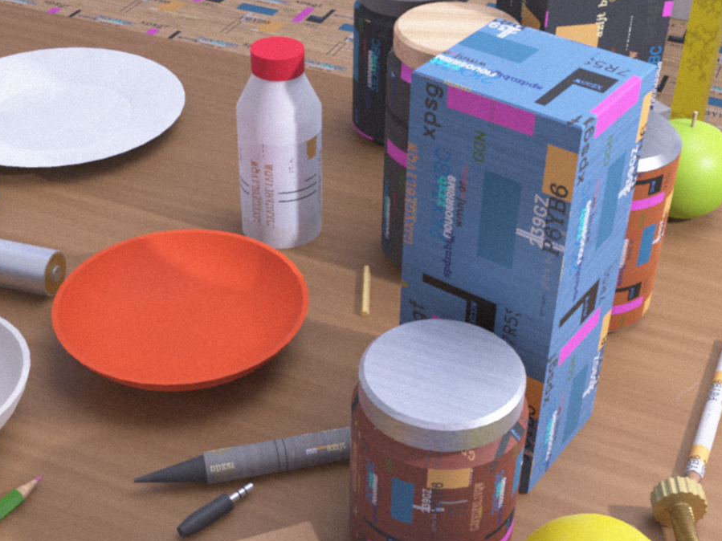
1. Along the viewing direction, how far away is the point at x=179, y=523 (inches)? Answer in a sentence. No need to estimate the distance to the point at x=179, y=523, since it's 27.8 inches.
Relative to the camera, the point at x=179, y=523 sits at a depth of 27.8 inches.
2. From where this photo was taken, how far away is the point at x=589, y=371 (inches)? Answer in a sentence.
The distance between the lens and the point at x=589, y=371 is 29.3 inches.
